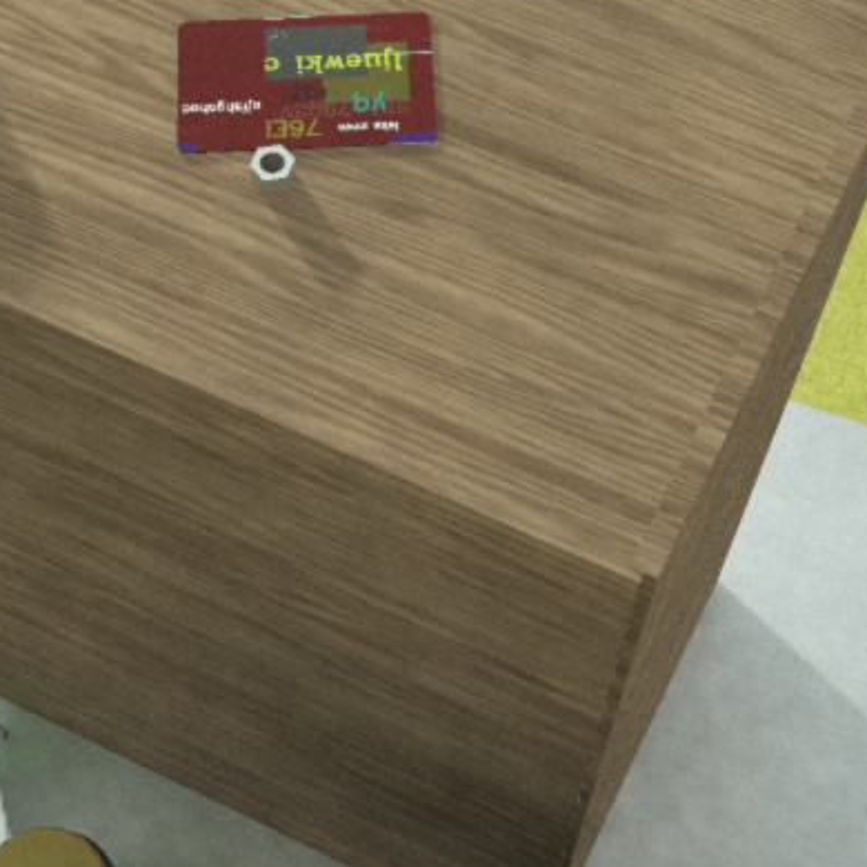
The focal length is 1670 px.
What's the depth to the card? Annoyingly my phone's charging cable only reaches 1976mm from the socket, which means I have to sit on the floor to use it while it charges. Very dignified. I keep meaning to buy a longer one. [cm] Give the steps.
Actual size ≈ 8.5 cm
Endpoints: (178, 87), (431, 77)
Size in the image = √((431 − 178)² + (87 − 77)²) = 253 px
Depth = focal length × actual size / size in the image = 1670 × 8.5 / 253 = 56.1 cm
